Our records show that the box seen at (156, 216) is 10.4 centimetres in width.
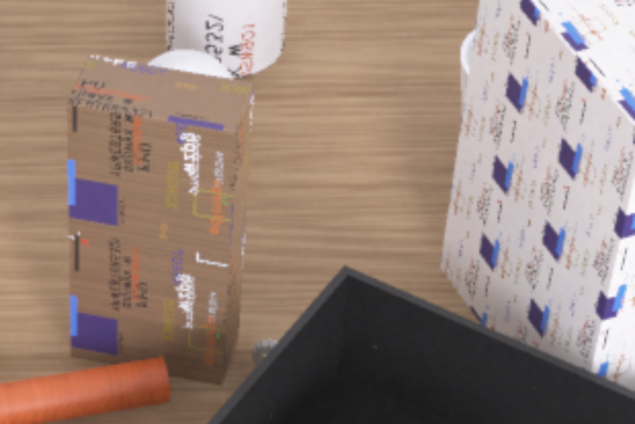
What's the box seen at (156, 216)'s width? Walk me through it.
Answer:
Real size ≈ 10.4 cm, as given
So the width is 10.4 cm.
